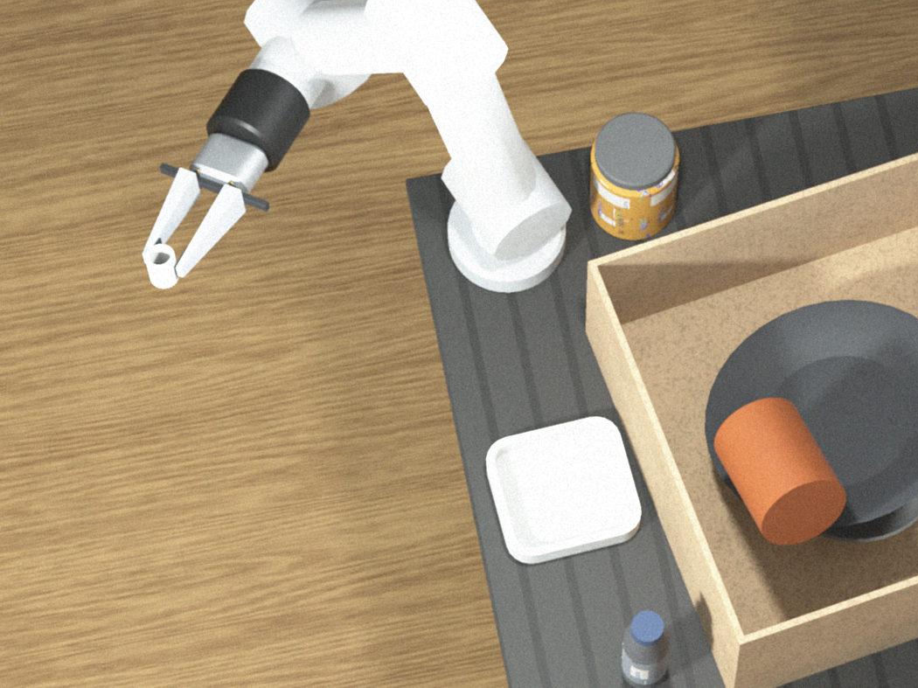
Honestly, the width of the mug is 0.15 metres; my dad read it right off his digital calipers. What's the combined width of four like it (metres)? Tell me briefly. It works out to 0.6 metres.
